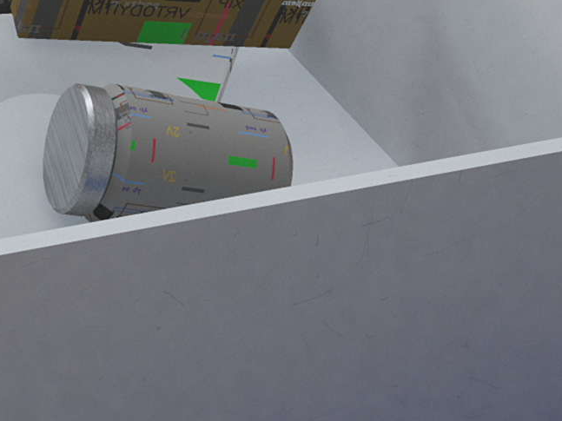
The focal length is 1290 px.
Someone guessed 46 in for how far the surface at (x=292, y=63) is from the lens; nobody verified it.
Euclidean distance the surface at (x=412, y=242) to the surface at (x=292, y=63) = 22 in
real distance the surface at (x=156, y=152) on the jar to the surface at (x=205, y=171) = 1 in
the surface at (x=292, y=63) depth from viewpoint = 40 in
